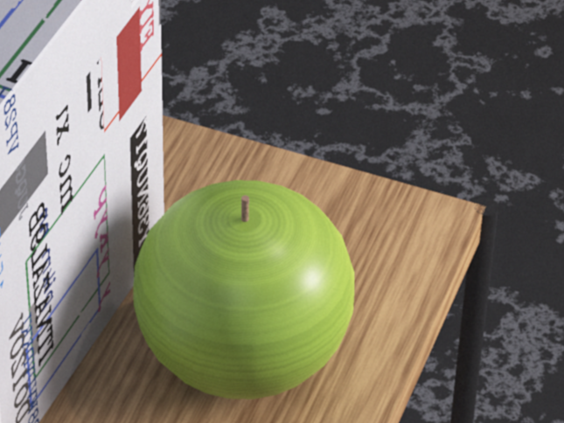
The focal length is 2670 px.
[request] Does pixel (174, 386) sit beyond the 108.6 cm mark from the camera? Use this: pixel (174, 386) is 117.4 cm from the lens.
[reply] Yes.
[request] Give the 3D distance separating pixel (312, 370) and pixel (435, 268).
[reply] 11.1 cm.
